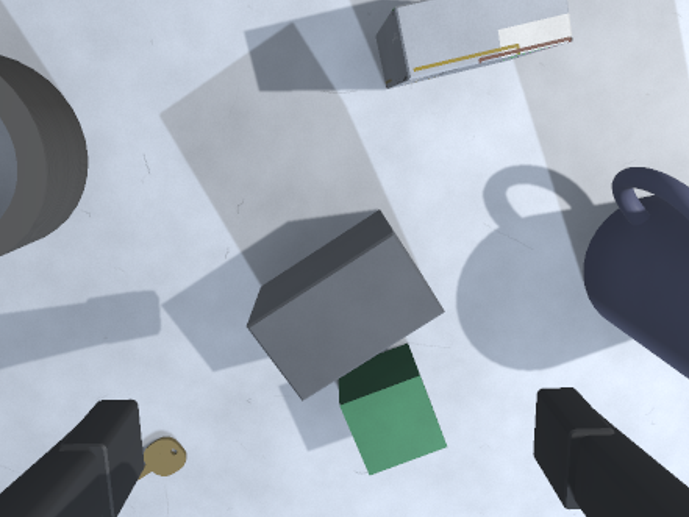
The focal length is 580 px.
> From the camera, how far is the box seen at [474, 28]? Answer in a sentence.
In camera coordinates, the box seen at [474, 28] has a depth of 22.1cm.
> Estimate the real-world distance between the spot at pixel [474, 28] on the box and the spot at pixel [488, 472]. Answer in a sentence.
From the spot at pixel [474, 28] on the box to the spot at pixel [488, 472] it is 26.7cm.
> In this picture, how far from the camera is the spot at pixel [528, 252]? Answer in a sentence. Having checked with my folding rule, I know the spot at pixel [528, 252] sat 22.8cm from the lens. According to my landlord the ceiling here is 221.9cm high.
In camera coordinates, the spot at pixel [528, 252] has a depth of 22.8cm.
